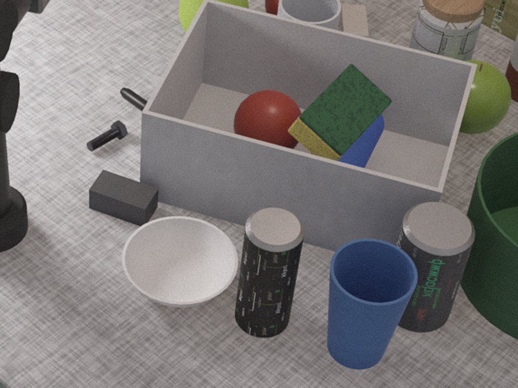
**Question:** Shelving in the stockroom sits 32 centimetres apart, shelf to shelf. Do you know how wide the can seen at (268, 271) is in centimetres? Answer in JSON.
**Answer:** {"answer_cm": 5.1}

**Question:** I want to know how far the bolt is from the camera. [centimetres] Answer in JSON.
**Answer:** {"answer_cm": 133.9}

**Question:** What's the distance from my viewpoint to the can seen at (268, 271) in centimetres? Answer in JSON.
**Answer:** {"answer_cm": 109.7}

